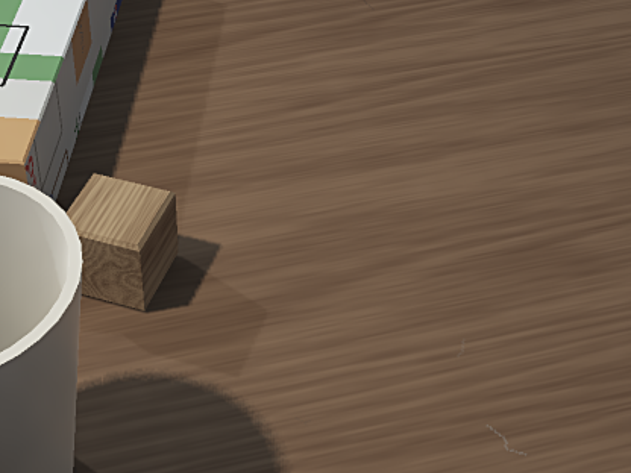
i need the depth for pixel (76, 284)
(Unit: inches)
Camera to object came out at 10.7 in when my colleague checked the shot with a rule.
10.7 in
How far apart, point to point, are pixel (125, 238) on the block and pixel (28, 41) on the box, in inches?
3.9 in
